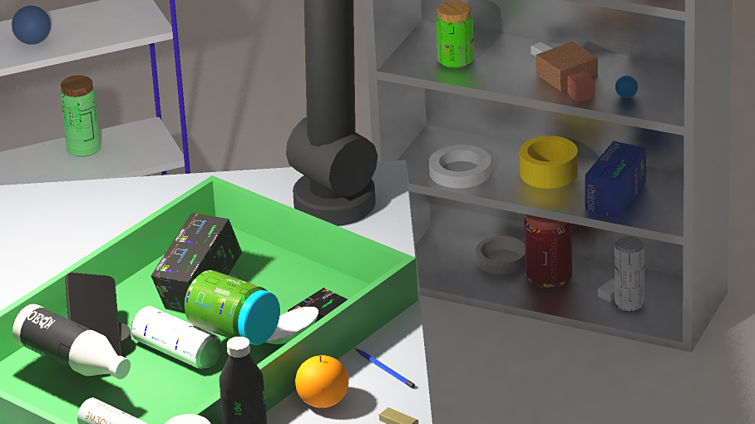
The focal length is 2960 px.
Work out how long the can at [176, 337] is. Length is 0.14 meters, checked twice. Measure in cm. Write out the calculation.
Physical size = 14.0 cm (as stated)
There's nothing to calculate: the length is 14.0 cm.
